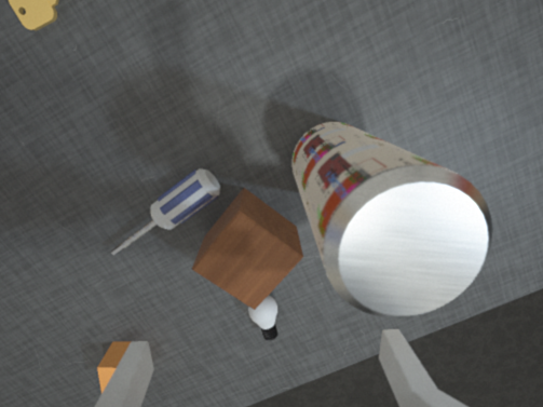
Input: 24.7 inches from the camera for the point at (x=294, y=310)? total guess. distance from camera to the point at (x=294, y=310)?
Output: Approximately 10.5 inches.
